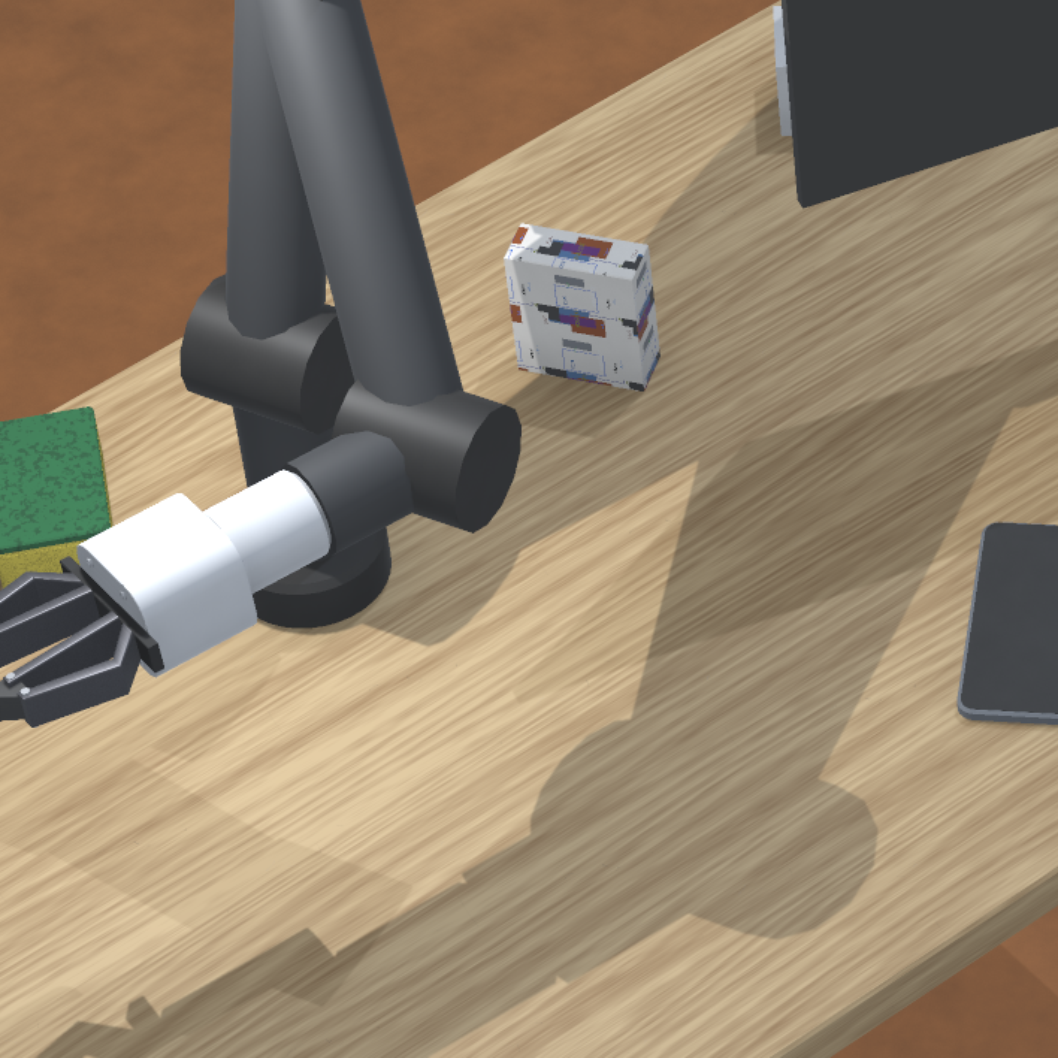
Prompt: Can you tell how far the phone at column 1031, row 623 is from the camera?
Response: 3.1 m

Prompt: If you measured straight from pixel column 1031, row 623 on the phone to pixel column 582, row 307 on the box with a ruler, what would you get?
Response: 0.32 m

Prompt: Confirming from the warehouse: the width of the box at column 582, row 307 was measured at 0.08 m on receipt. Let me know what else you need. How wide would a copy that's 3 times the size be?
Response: 0.24 m

